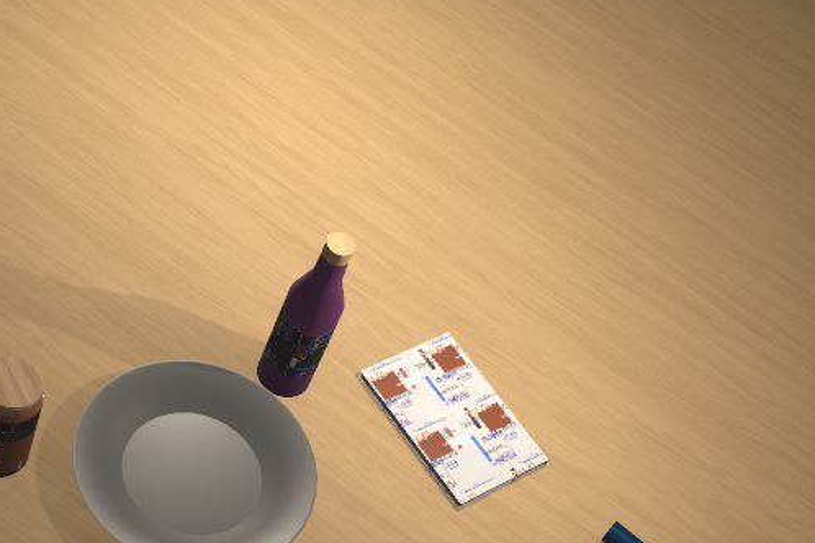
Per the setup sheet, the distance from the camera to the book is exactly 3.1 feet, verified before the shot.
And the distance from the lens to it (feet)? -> 3.1 feet.
